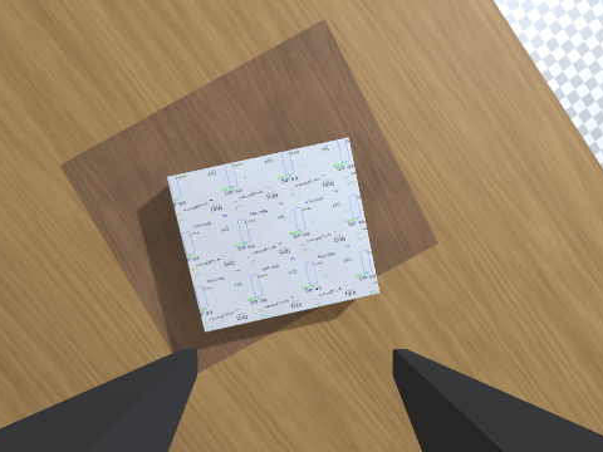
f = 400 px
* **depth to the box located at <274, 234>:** 38.2 cm
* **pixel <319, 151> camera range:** 37.8 cm
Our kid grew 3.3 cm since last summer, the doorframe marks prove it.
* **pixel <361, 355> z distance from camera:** 44 cm
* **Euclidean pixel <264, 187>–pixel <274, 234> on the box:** 4.5 cm
